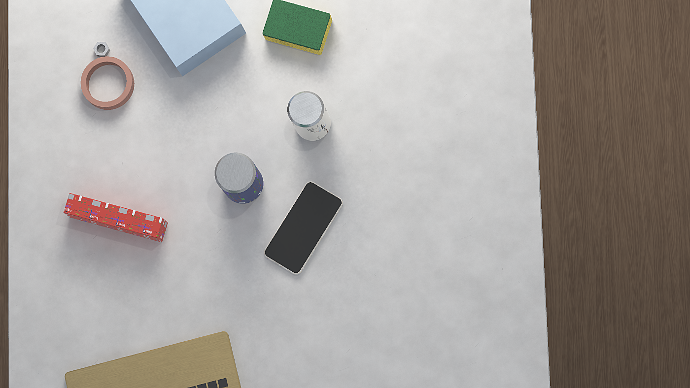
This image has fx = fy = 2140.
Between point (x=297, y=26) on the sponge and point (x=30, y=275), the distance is 0.67 metres.
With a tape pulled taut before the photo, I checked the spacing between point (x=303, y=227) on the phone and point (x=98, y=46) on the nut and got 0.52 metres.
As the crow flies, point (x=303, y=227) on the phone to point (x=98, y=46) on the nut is 0.52 metres.
